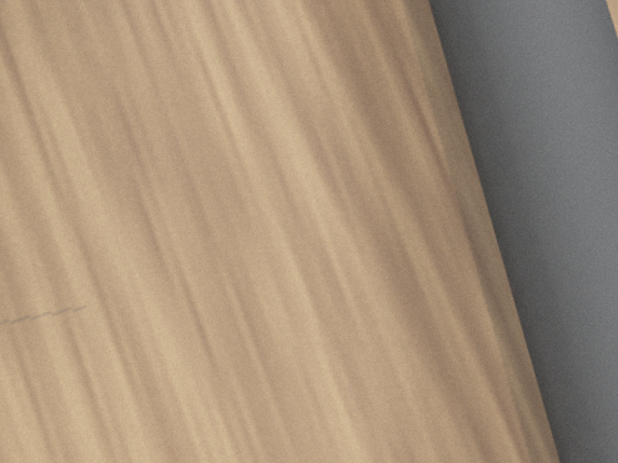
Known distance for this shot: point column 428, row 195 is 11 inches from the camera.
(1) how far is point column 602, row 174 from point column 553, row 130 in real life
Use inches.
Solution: 0.4 inches
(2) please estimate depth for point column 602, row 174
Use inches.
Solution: 9.9 inches
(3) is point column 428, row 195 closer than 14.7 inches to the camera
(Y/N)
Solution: Y
